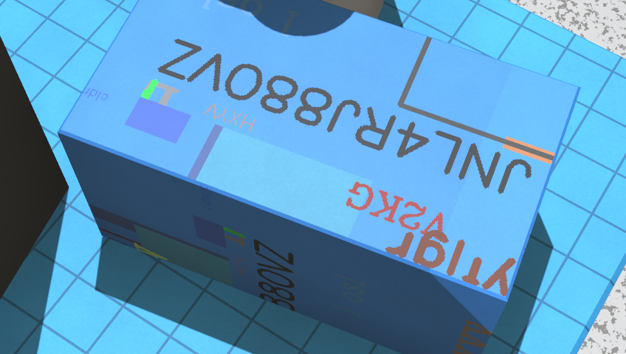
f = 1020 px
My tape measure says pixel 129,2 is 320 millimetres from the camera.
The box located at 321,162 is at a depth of 228 millimetres.
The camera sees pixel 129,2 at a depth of 320 millimetres.
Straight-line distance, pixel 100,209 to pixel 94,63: 63 millimetres.
